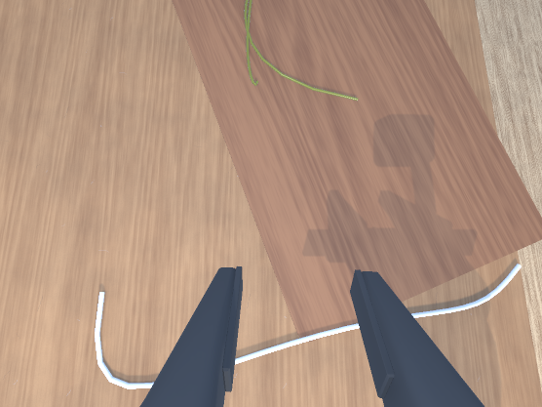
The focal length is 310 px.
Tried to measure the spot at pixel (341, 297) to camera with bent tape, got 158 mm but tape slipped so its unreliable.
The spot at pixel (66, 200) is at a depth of 293 mm.
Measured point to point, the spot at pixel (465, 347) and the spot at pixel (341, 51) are 342 mm apart.
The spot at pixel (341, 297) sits 306 mm from the camera.
